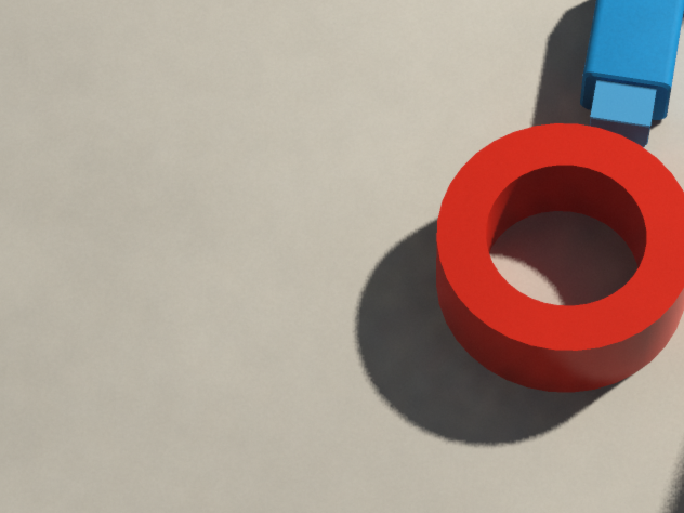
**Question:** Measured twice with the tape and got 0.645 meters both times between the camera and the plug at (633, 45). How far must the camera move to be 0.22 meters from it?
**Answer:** 0.425 meters

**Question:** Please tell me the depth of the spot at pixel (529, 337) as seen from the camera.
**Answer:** About 0.601 meters

